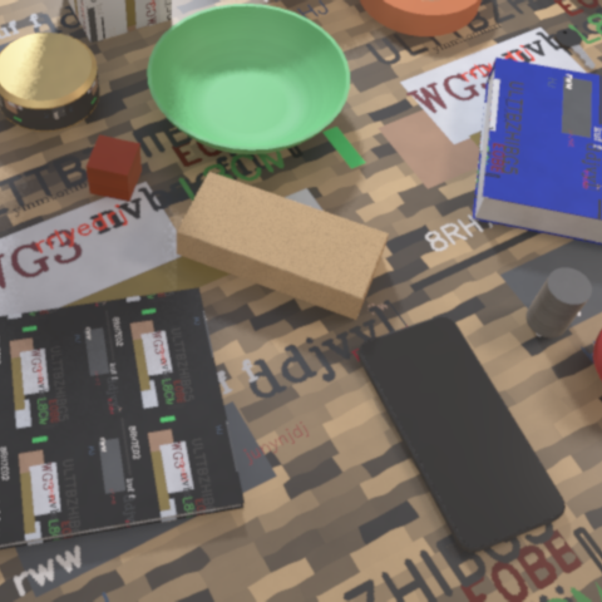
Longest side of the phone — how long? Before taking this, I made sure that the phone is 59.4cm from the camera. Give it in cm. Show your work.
Depth ≈ 59.4 cm, as given
Edge pixels: (406, 327), (517, 535)
Size in the image = √((517 - 406)² + (535 - 327)²) = 236 px
Focal length ≈ 900 px
Physical size = depth · size in the image / focal length = 59.4 · 236 / 900 = 15.6 cm
